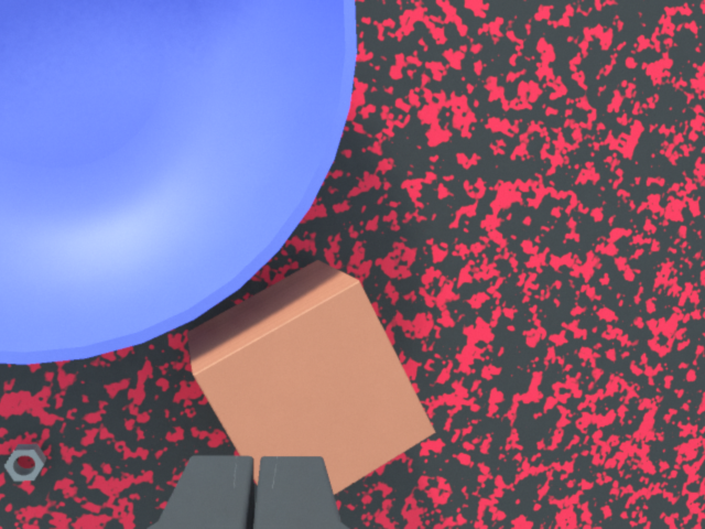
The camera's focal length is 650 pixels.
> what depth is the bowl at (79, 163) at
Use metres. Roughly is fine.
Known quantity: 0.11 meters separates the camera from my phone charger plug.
0.19 meters
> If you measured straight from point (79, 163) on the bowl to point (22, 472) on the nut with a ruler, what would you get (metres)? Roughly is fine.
0.1 meters
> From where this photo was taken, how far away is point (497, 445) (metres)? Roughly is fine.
0.24 meters
